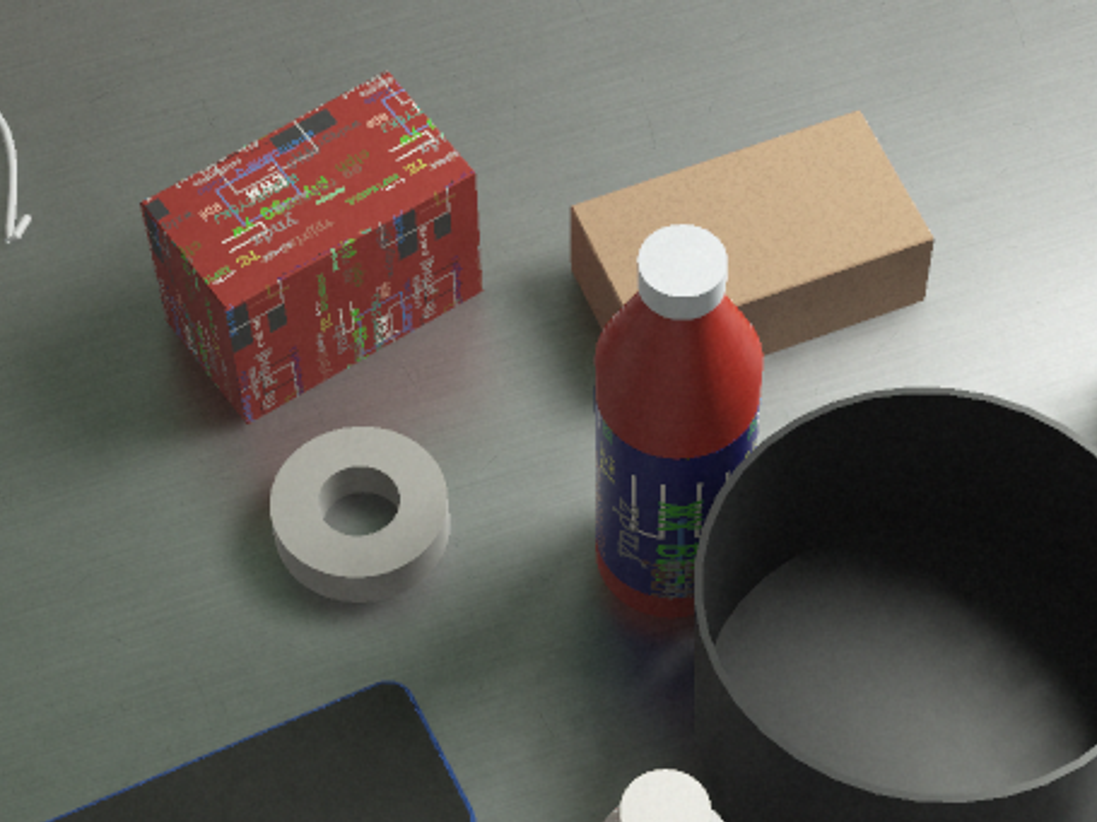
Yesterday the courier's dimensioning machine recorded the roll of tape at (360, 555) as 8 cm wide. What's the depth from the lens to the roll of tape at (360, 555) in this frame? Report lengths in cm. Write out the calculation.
Actual span = 8.0 cm, as given
Opposite edges: (271, 514), (447, 514)
Apparent span = 447 - 271 = 176 px
Focal length ≈ 2980 px
Distance from the camera = focal length * actual span / apparent span = 2980 * 8.0 / 176 = 135.5 cm
